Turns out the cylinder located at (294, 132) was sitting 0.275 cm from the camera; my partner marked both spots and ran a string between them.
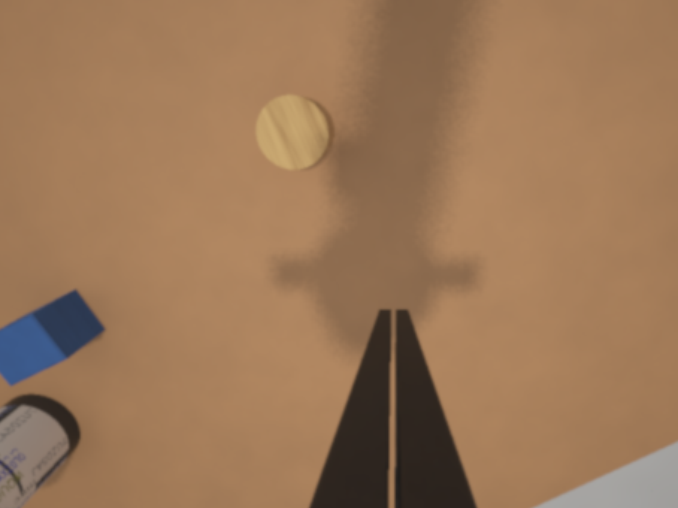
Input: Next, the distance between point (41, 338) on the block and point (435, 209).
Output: 0.29 meters
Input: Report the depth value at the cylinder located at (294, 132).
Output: I think there's been a mix-up: it looks like 0.275 meters, not 0.275 cm.
